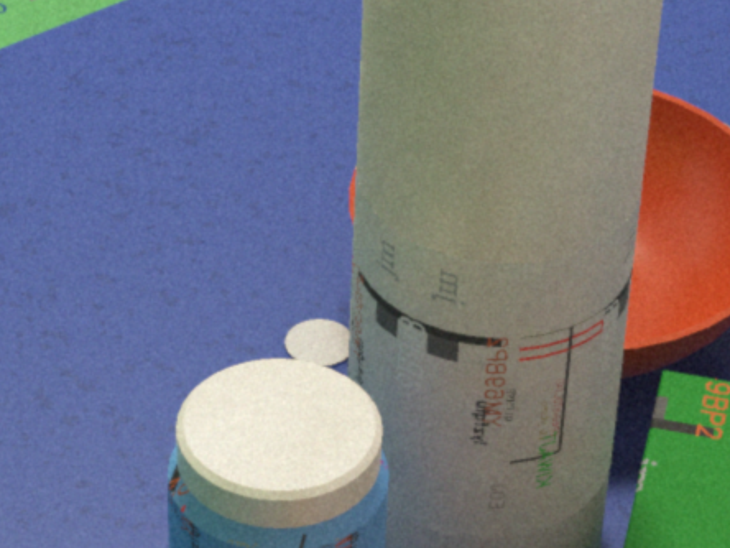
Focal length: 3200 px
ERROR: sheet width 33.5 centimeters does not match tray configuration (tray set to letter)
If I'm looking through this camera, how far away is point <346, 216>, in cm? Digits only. 121
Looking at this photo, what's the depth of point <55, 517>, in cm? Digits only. 108.3
